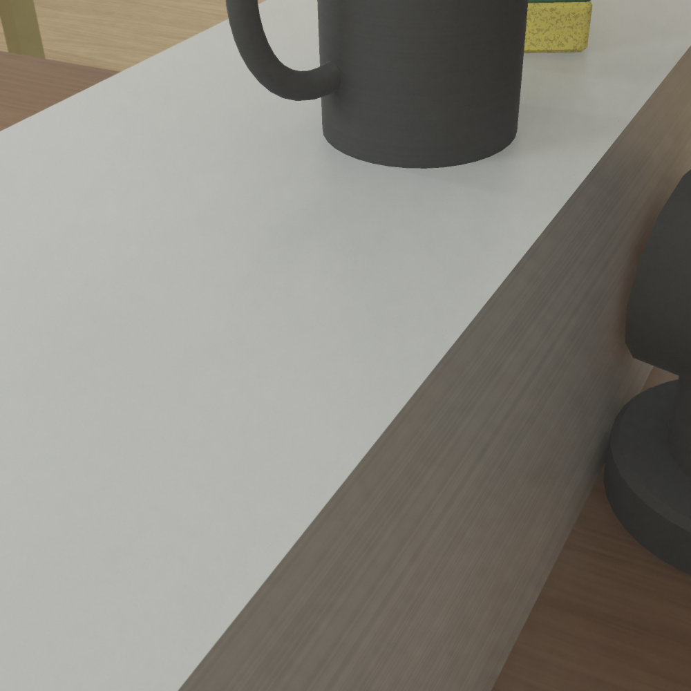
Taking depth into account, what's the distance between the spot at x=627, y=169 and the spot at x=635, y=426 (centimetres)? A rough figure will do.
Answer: 18
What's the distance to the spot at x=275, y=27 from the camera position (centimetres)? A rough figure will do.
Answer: 46
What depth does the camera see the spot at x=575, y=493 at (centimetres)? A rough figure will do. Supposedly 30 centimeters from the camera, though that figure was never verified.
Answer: 49
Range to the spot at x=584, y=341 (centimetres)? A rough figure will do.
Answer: 40
